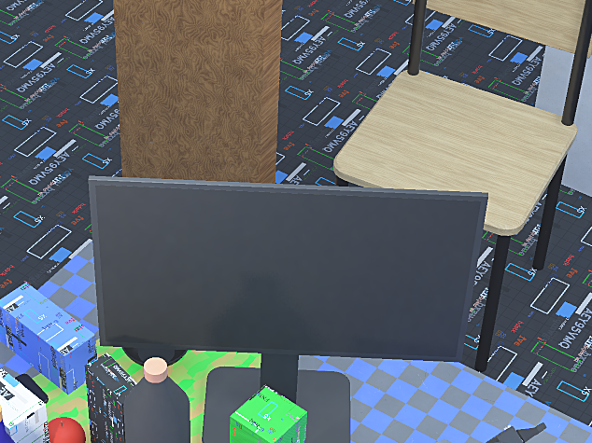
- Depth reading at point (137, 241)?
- 6.9 ft.
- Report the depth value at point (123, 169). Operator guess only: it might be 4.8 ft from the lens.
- 12.6 ft.
